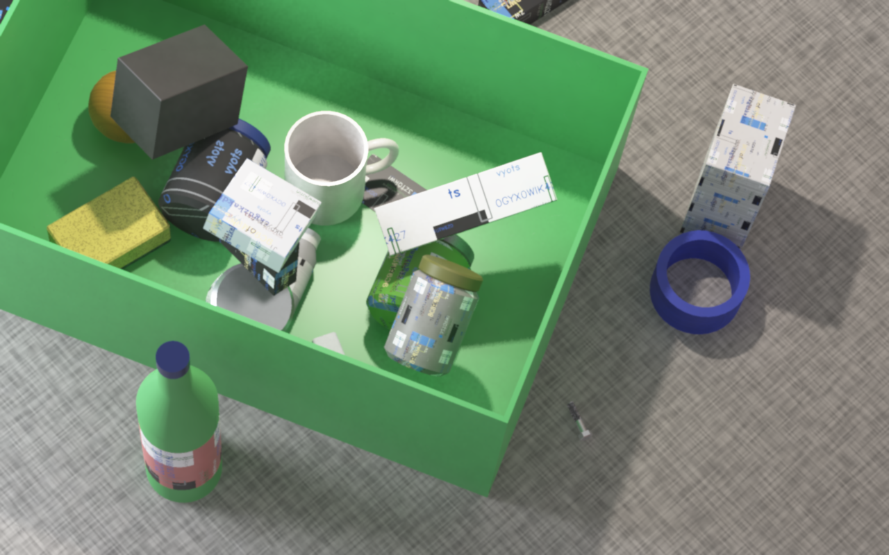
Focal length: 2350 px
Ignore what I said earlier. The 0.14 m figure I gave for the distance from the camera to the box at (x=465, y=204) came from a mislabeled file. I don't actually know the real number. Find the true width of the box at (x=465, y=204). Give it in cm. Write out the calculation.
Distance from the camera ≈ 232.5 cm
Edges: (457, 180), (473, 227)
Size in pixels = √((473 - 457)² + (227 - 180)²) = 50 px
True size = distance from the camera · size in pixels / focal length = 232.5 · 50 / 2350 = 4.9 cm
